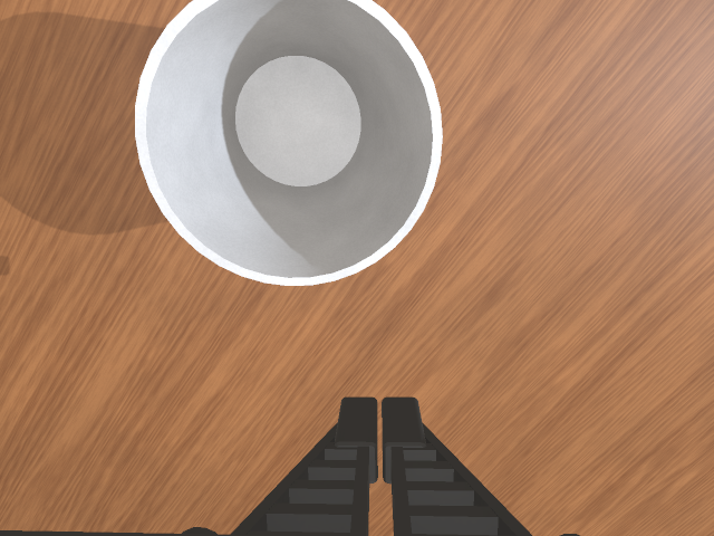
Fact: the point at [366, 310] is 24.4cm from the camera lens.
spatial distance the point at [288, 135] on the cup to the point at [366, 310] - 10.2cm
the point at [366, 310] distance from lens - 24.4cm
